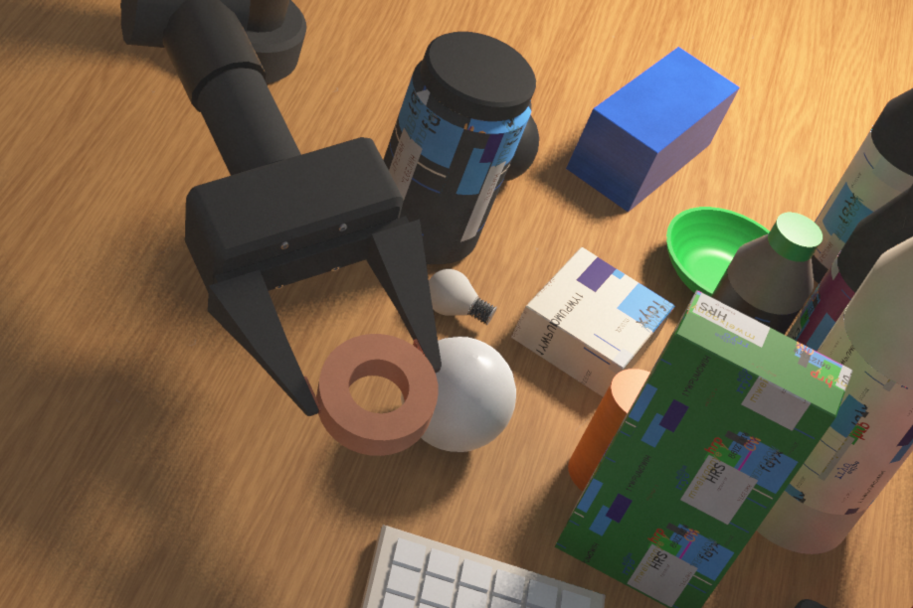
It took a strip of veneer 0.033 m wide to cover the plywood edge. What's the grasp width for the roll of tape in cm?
approx. 6.2 centimeters
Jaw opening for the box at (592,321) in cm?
approx. 7.6 centimeters
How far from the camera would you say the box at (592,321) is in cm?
approx. 104.4 centimeters
